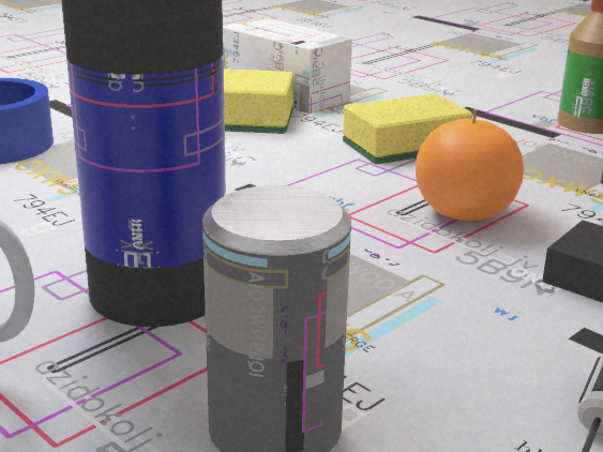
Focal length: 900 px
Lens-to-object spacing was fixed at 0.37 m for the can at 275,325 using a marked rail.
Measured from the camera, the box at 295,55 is 0.852 m away.
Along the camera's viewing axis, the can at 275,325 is 0.37 m out.
